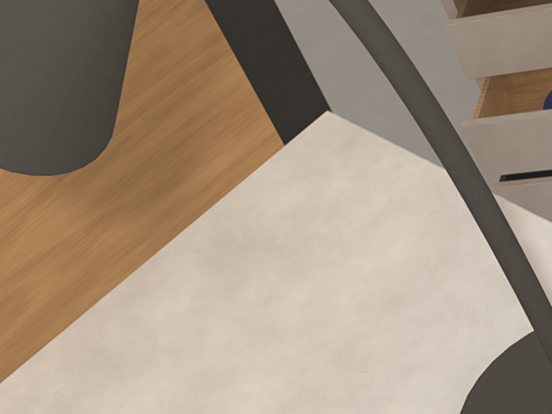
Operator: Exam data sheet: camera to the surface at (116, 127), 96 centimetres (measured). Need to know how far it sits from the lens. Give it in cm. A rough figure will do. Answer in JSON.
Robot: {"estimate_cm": 96}
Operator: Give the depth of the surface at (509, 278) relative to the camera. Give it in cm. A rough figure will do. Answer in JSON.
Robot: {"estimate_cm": 58}
